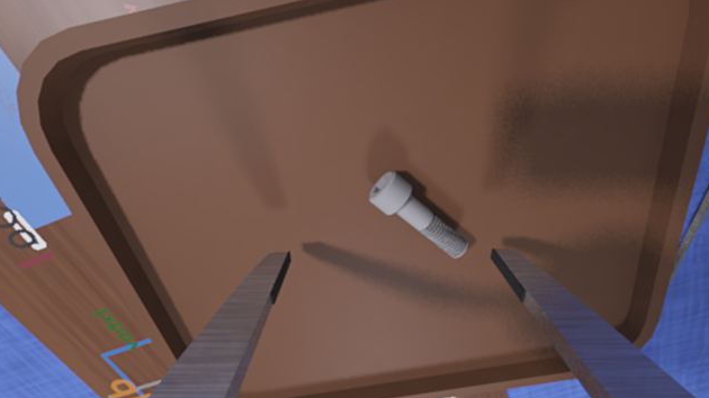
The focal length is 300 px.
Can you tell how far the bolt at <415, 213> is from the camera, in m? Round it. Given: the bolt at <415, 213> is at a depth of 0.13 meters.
0.13 meters
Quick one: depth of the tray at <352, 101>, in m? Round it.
0.13 meters
